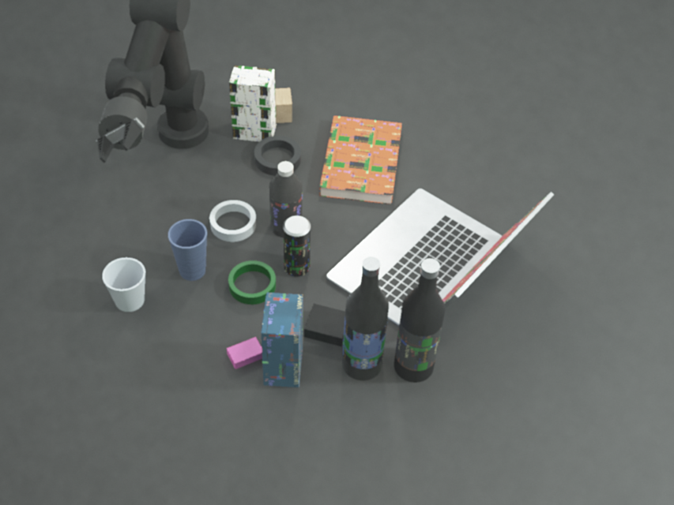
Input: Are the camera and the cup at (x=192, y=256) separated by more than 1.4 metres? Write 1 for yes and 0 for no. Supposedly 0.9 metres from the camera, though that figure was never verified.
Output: 1
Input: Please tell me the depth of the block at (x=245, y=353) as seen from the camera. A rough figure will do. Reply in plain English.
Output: I'd say 1.8 metres.
